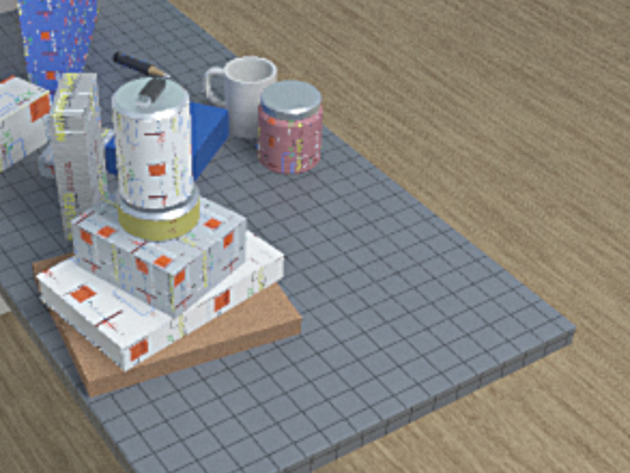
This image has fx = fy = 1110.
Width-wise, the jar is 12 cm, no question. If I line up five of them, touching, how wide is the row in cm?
Going by the figure you gave, it's 60 cm.
